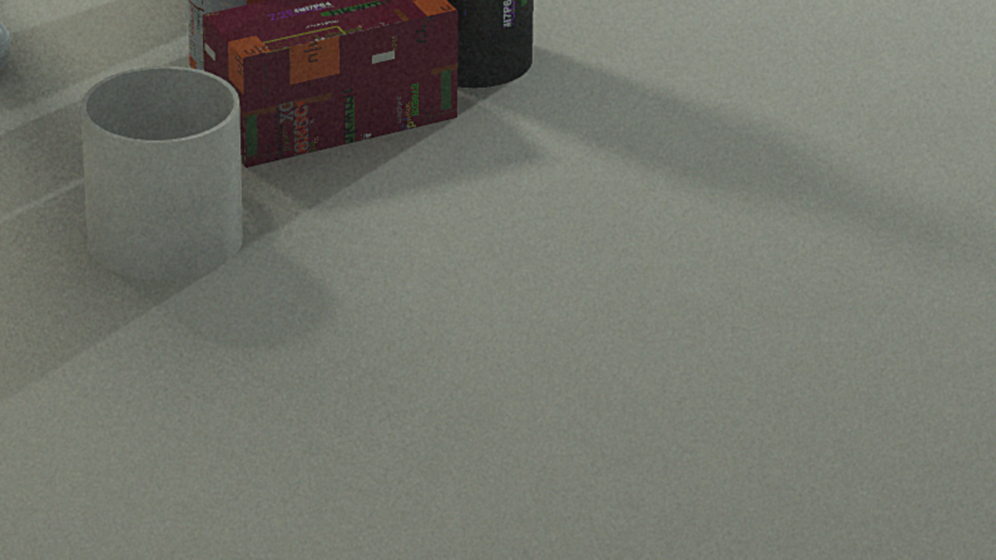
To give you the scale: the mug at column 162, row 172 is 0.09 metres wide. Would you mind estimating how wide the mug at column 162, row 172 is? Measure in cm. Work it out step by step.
Physical span ≈ 9.0 cm (given)
There's nothing to calculate: the width is 9.0 cm.
